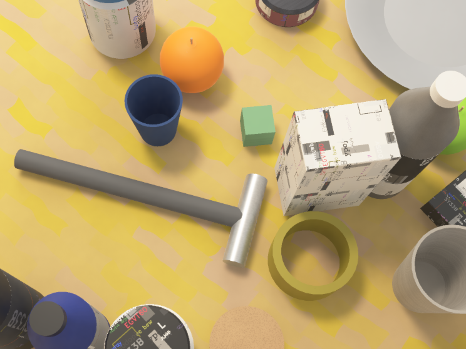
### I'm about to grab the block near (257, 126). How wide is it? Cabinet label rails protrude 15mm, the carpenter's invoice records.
The block near (257, 126): about 41mm.

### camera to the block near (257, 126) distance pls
698mm from the camera.

